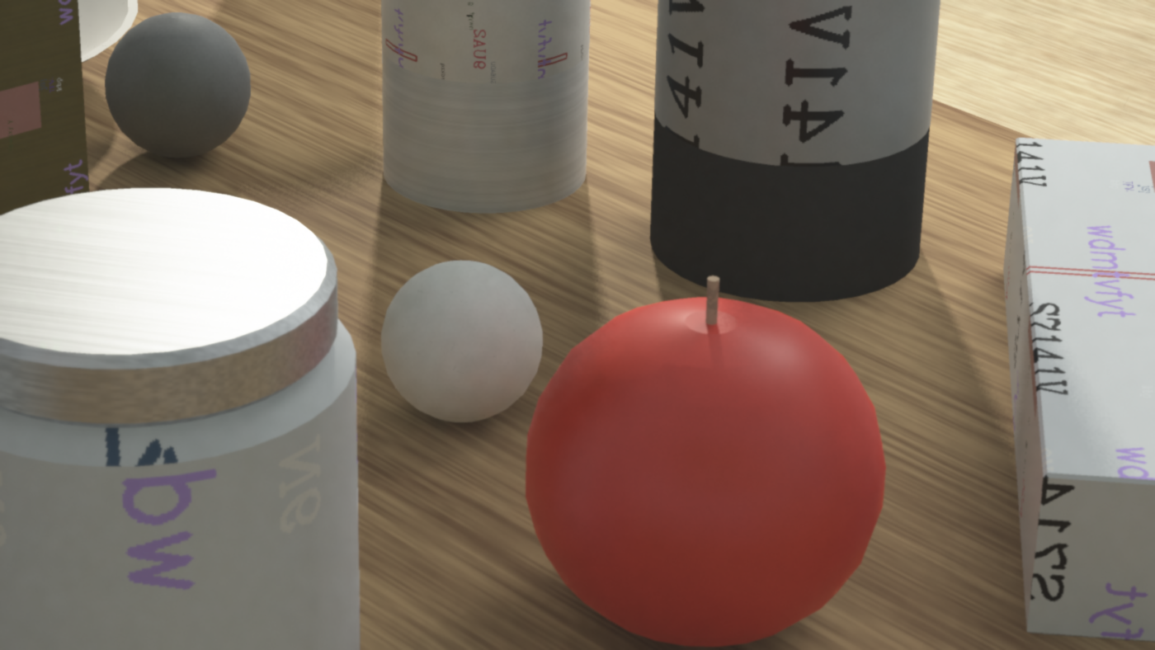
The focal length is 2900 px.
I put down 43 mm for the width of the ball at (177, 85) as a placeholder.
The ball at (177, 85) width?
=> Something like 42 mm.
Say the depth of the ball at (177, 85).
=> Approximately 836 mm.
